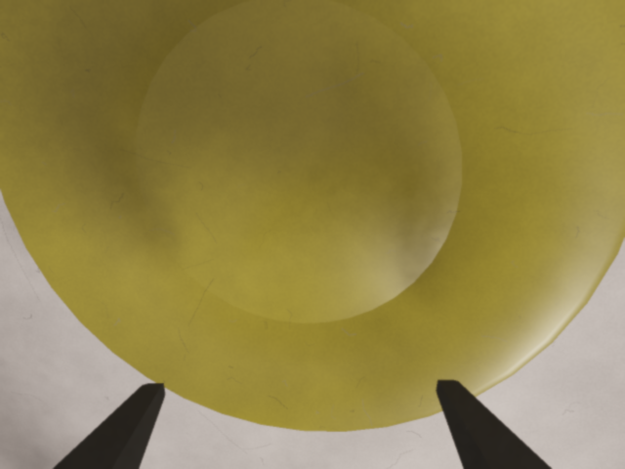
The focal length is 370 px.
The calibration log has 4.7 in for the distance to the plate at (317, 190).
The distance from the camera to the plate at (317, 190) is 4.7 in.
